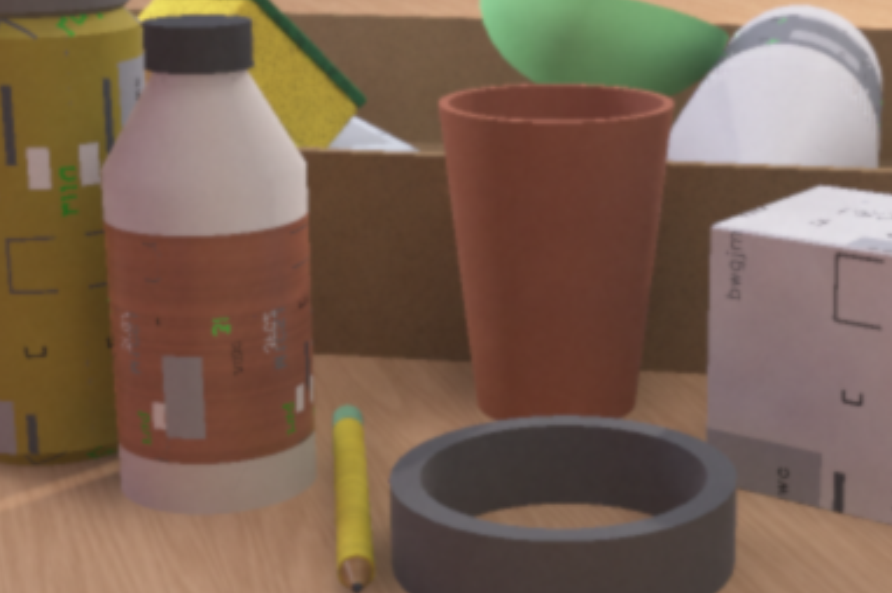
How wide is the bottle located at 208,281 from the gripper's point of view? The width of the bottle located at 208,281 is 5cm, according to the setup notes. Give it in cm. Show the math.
Real span ≈ 5.0 cm, as given
No estimate is needed, so the answer is 5.0 cm.
